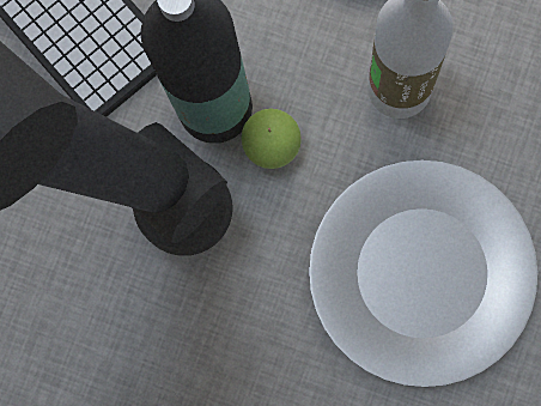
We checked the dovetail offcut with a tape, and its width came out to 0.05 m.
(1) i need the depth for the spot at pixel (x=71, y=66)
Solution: 1.141 m.
